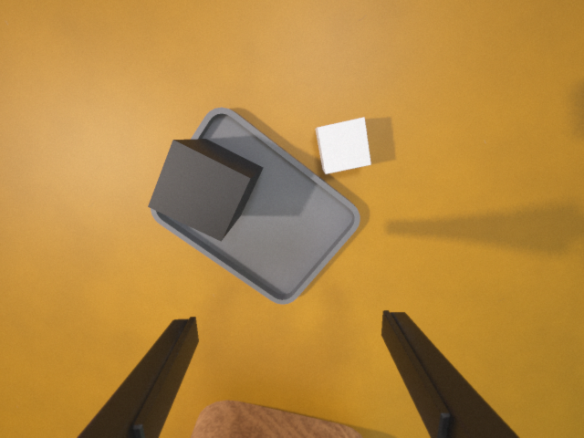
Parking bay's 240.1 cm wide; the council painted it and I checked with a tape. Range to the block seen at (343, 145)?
17.7 cm.

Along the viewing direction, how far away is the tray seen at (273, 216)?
21.6 cm.

